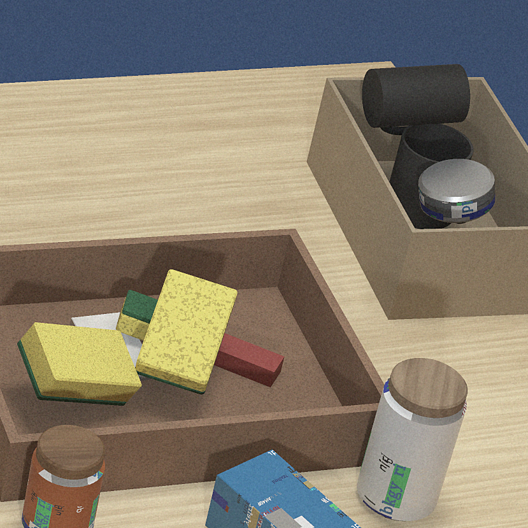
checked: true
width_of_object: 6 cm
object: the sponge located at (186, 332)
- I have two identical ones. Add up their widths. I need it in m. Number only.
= 0.12
